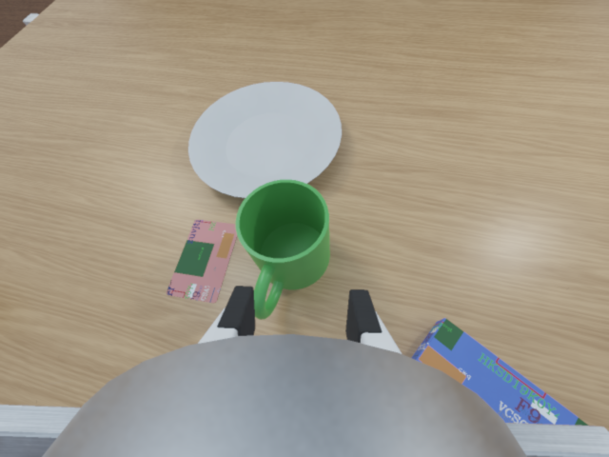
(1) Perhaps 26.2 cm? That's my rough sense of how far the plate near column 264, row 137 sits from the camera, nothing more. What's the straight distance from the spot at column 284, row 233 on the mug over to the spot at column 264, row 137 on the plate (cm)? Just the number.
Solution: 14
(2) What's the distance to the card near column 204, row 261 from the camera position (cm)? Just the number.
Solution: 29.4
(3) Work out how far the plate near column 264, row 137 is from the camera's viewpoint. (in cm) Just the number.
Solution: 36
